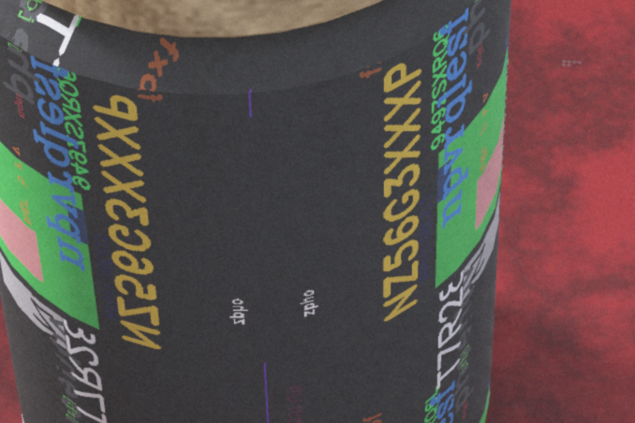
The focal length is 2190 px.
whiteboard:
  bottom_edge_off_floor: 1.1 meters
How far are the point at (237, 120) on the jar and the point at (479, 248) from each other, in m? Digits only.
0.063
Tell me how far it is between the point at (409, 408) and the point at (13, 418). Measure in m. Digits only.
0.081
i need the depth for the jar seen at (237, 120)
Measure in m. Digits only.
0.281
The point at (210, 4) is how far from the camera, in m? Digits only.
0.271
